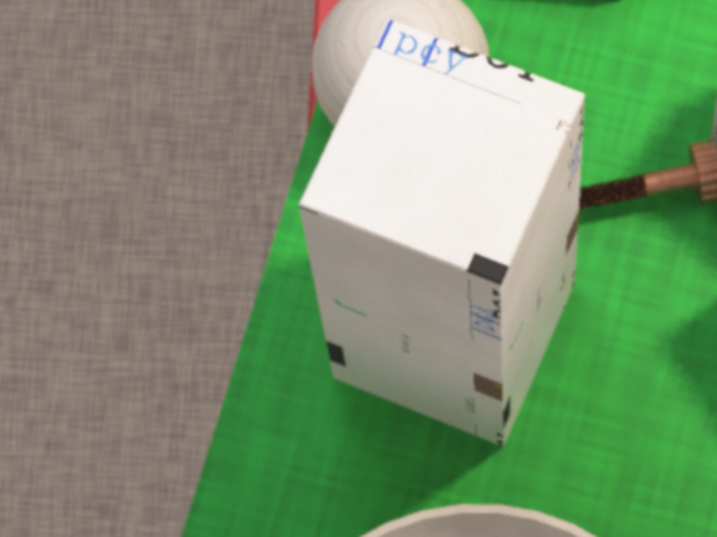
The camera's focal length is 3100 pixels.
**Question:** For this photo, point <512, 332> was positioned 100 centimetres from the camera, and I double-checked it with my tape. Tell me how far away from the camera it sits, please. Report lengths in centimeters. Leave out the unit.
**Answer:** 100

